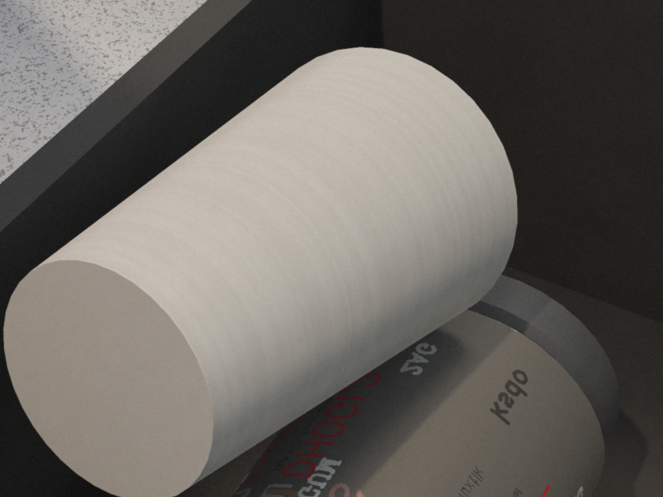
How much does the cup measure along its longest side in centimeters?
11.5
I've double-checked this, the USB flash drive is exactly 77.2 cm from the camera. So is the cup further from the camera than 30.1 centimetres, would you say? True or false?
False
